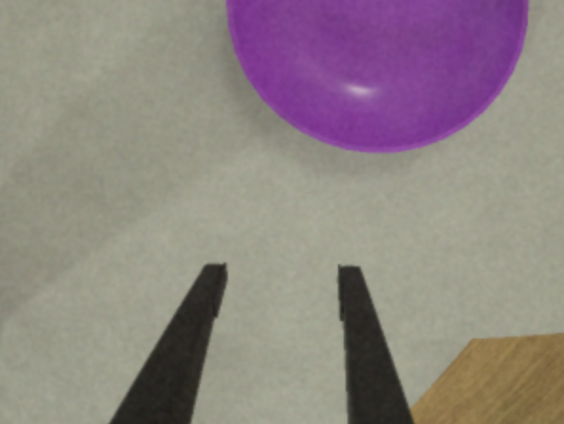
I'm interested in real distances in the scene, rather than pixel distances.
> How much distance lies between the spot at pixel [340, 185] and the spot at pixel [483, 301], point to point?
14.5 cm
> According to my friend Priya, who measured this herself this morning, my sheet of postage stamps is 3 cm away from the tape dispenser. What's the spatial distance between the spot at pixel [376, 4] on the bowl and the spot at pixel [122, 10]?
14.2 cm
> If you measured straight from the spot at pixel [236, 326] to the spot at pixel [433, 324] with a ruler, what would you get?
15 cm
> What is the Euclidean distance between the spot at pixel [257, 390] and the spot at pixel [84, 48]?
30.5 cm
